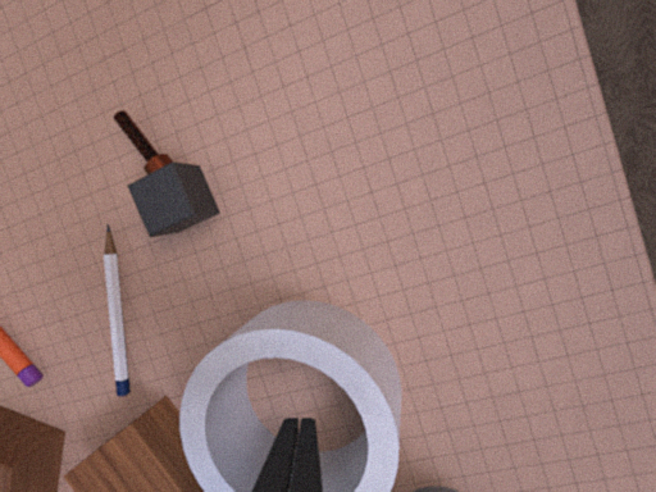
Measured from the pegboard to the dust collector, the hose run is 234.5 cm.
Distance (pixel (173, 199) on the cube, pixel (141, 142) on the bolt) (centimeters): 4.5
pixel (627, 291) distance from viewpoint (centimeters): 18.6
